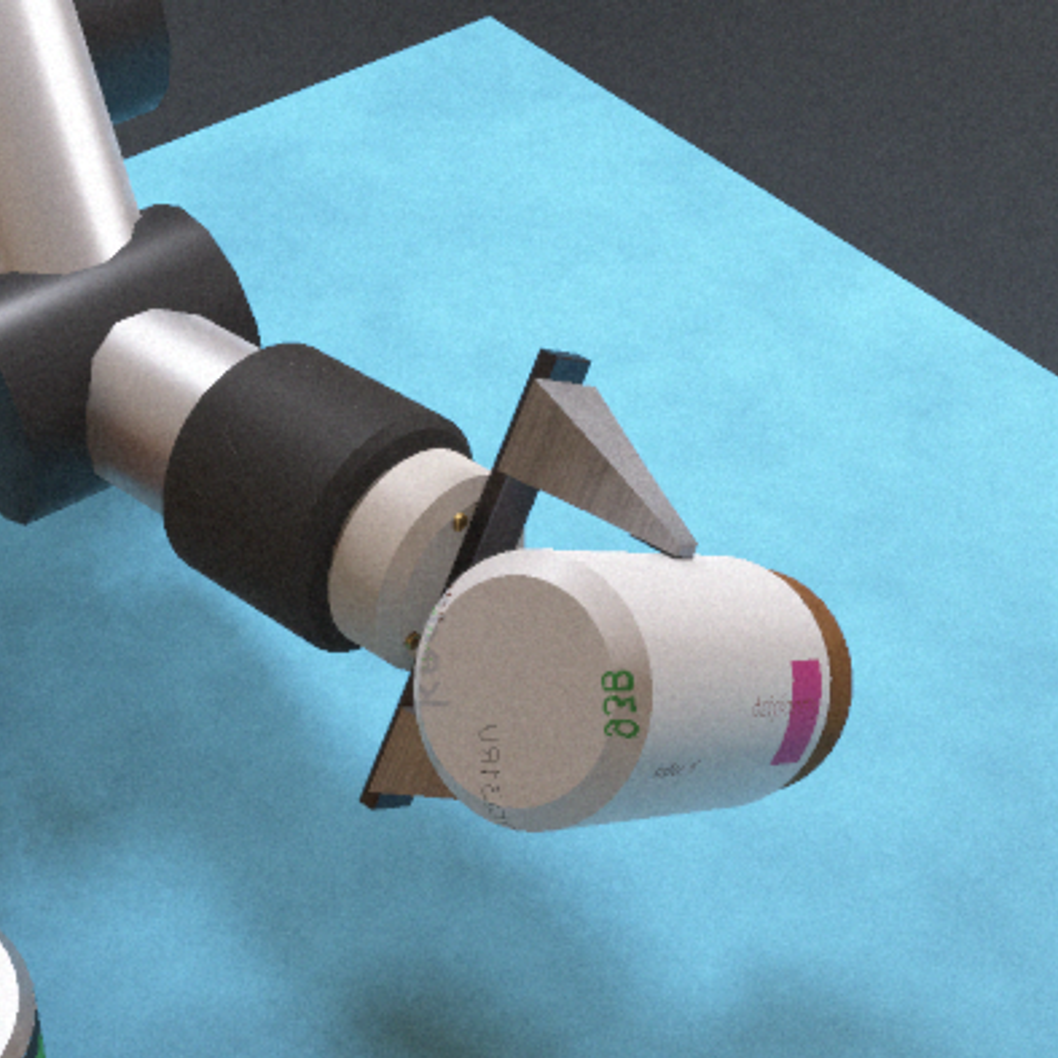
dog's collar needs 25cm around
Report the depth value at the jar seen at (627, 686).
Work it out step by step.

True size ≈ 6.2 cm
Opposite edges: (633, 554), (633, 820)
Size in the image = 820 - 554 = 266 px
Focal length ≈ 2300 px
Depth = focal length * true size / size in the image = 2300 * 6.2 / 266 = 53.6 cm
